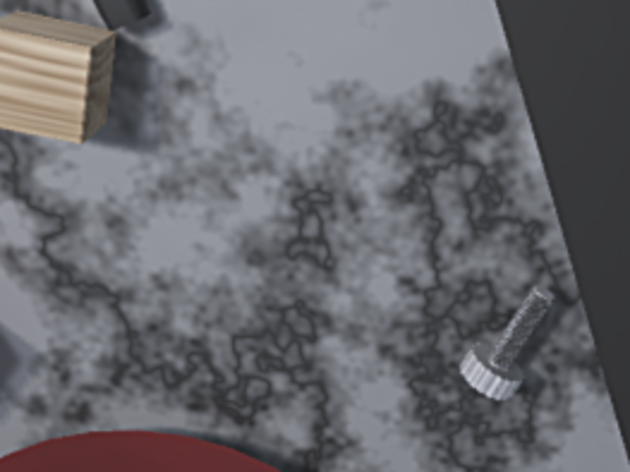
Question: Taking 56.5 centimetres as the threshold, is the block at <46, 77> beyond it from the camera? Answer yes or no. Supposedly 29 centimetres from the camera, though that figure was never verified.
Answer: No

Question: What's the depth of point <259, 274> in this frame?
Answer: 45 centimetres

